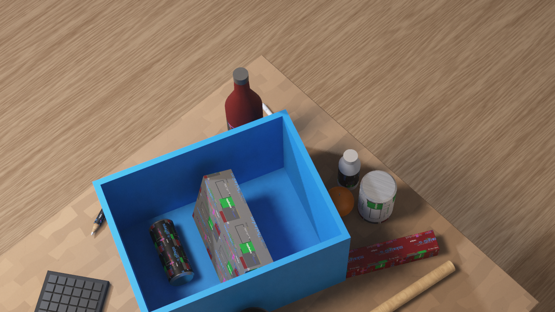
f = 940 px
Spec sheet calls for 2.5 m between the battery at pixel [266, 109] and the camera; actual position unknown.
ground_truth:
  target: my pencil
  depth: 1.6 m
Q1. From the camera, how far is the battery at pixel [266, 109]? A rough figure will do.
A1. 2.1 m

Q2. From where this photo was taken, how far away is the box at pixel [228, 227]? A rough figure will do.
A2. 1.8 m

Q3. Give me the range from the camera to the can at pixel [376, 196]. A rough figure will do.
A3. 1.9 m

